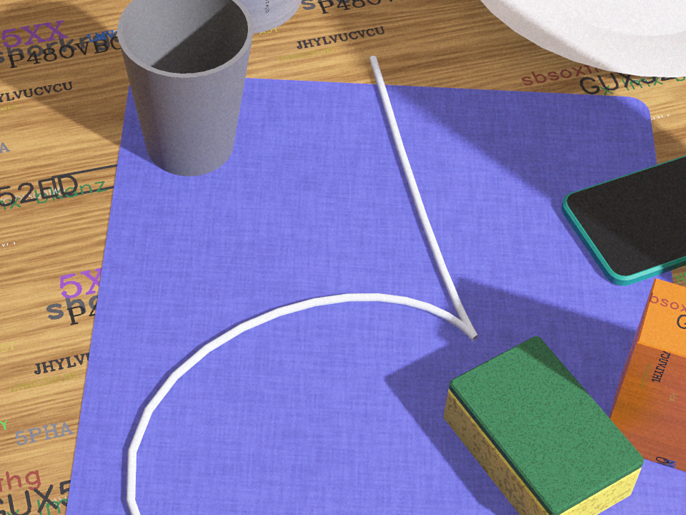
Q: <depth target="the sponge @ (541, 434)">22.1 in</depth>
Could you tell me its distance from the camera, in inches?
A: The depth is 22.1 in.
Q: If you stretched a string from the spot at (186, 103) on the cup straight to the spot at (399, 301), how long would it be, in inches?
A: I get 4.5 in.
